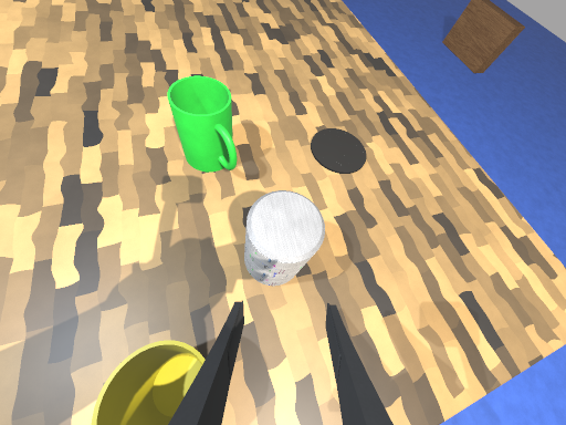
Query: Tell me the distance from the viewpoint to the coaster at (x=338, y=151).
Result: 16.4 inches
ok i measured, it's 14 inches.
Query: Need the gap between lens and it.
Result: 14 inches
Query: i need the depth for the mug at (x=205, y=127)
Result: 9.5 inches
